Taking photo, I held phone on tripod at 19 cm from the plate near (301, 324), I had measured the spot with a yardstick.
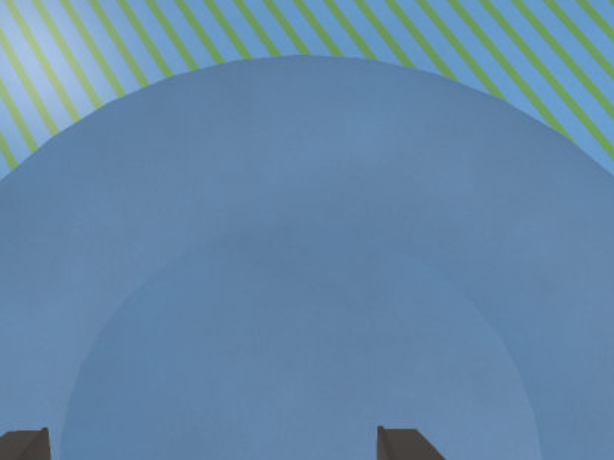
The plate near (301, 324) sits 19 cm from the camera.
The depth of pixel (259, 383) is 18 cm.
